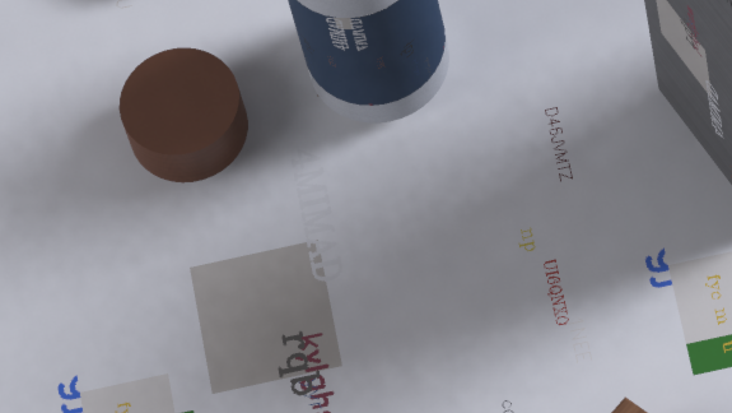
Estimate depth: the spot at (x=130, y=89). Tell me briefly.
Estimated at 1.99 m.
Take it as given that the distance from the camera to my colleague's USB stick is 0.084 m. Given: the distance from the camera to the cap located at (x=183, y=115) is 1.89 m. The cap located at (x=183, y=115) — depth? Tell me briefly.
Based on your figure, 1.89 m.
